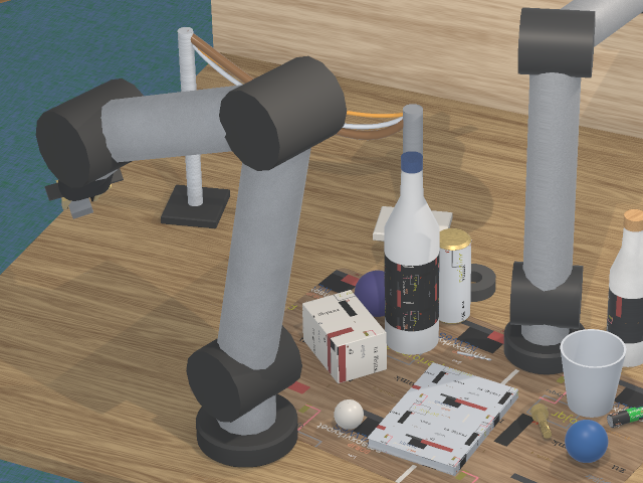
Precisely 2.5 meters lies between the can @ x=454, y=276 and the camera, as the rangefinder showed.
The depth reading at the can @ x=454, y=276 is 2.5 meters.
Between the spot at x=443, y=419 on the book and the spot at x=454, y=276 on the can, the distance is 0.18 meters.
